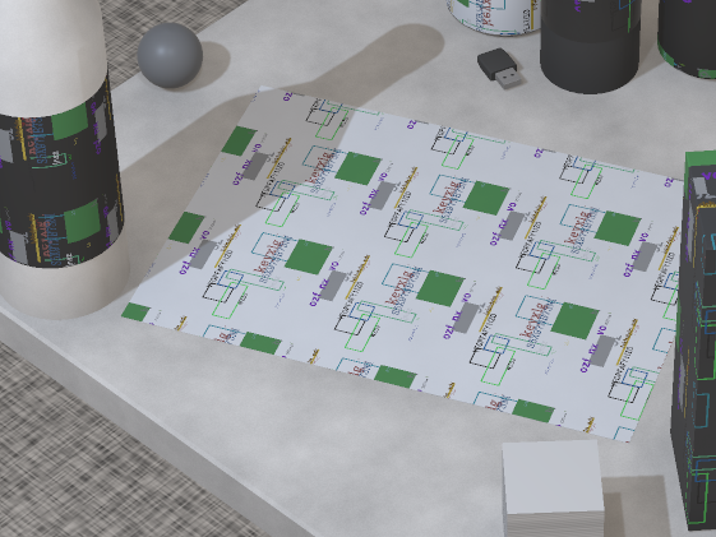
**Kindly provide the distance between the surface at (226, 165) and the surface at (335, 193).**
0.07m

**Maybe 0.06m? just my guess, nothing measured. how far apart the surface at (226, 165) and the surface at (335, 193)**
0.07m

